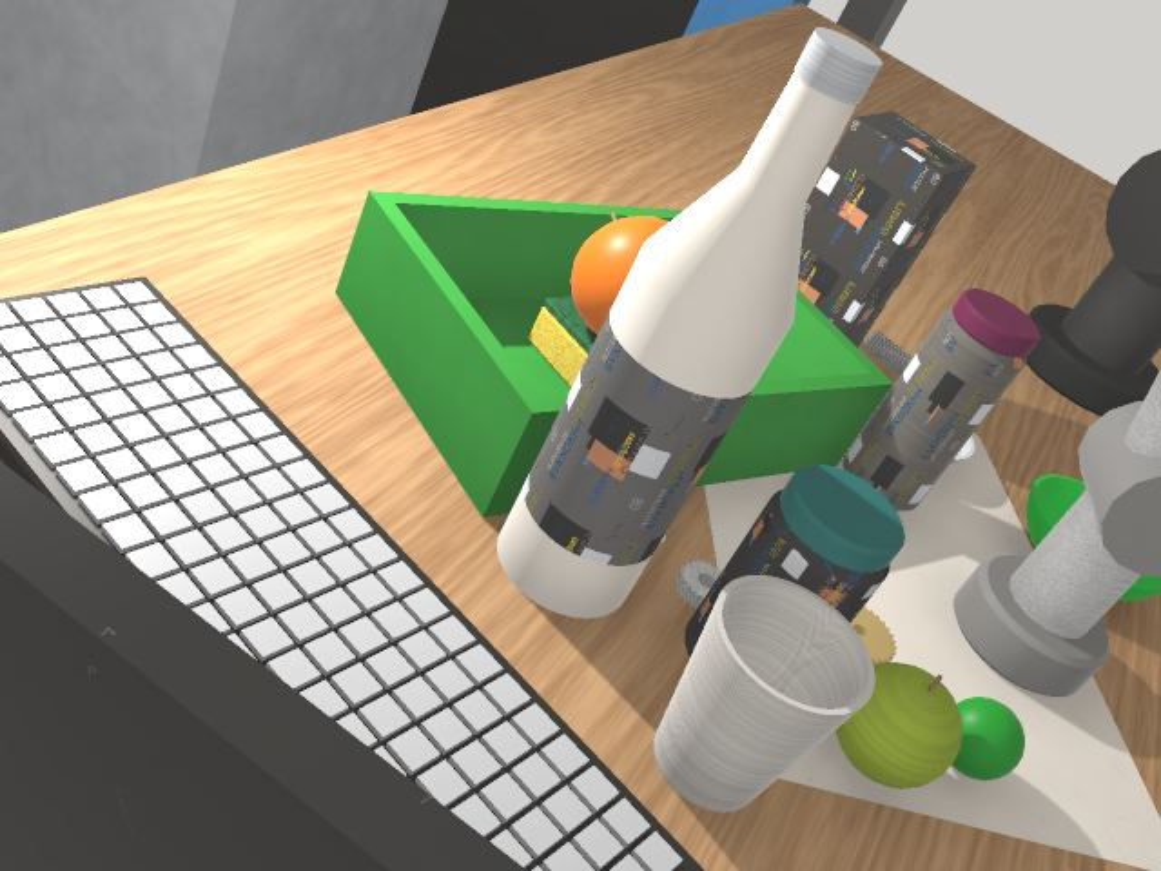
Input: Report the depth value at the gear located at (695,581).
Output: ~65.2 cm
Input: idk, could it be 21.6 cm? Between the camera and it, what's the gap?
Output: ~65.2 cm
